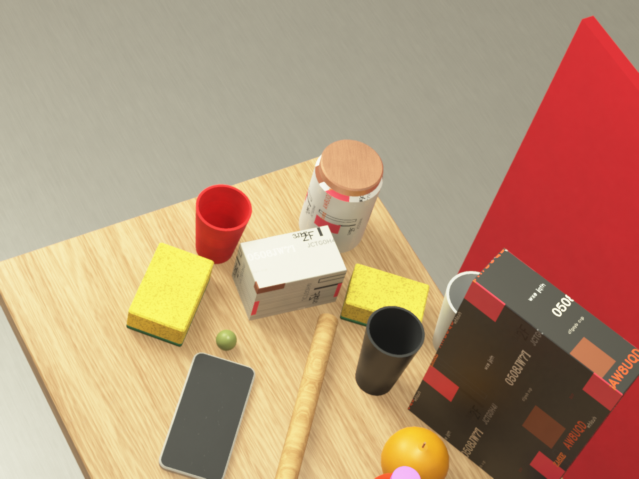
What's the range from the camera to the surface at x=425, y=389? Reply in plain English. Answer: The depth at the surface at x=425, y=389 is 5.4 ft.
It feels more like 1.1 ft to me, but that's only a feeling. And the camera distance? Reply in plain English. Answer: The camera sees the surface at x=425, y=389 at a depth of 5.4 ft.
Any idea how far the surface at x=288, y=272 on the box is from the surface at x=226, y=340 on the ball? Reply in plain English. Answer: The 3D distance between the surface at x=288, y=272 on the box and the surface at x=226, y=340 on the ball comes to 0.4 ft.
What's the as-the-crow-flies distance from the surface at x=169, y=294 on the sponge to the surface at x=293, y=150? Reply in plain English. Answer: Measured point to point, the surface at x=169, y=294 on the sponge and the surface at x=293, y=150 are 4.6 ft apart.
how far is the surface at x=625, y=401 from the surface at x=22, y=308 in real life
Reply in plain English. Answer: As the crow flies, the surface at x=22, y=308 to the surface at x=625, y=401 is 3.1 ft.
